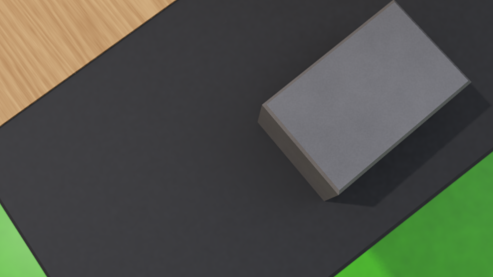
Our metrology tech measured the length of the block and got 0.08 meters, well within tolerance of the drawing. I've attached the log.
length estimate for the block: 0.08 meters.
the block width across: 0.05 meters.
